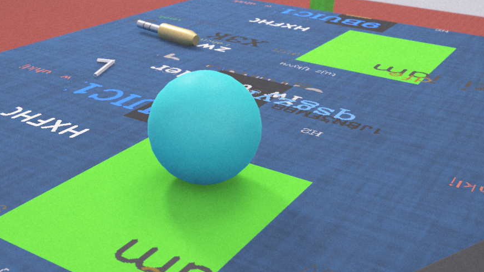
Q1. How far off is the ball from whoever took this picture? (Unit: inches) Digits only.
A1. 10

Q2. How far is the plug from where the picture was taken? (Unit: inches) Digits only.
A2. 19.4

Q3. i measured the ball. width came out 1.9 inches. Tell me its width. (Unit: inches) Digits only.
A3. 1.9

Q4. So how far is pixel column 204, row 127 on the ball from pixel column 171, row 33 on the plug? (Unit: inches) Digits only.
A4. 9.9

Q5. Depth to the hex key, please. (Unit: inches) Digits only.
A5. 16.9

